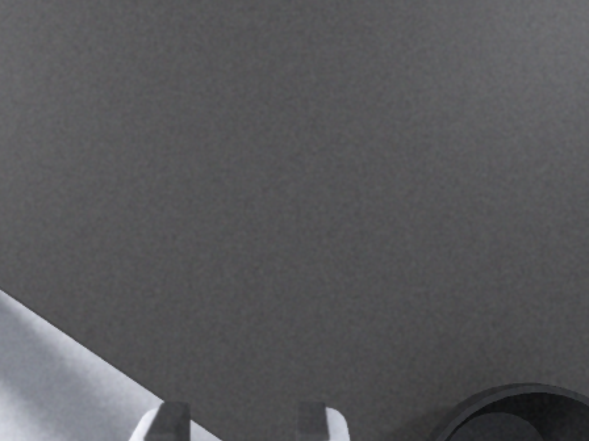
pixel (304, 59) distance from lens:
263 millimetres.
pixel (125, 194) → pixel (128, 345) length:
68 millimetres.
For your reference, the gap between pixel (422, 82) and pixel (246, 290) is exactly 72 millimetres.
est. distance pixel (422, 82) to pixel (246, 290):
72 millimetres.
